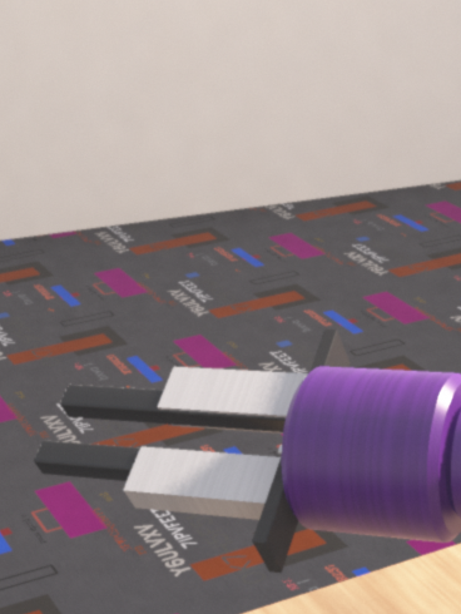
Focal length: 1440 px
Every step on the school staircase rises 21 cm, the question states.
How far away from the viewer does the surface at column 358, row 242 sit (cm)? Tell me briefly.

Around 304.1 cm.

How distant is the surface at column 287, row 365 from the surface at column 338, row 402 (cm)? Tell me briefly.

My estimate is 194.2 cm.

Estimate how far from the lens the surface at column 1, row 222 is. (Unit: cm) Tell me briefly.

313.5 cm, roughly.

